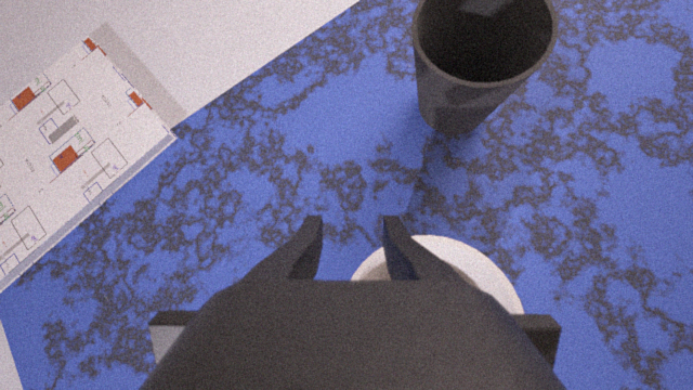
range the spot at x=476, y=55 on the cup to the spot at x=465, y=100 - 8cm
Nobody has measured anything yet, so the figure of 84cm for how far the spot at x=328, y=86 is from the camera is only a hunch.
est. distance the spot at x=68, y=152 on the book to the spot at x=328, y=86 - 25cm
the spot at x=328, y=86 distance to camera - 30cm
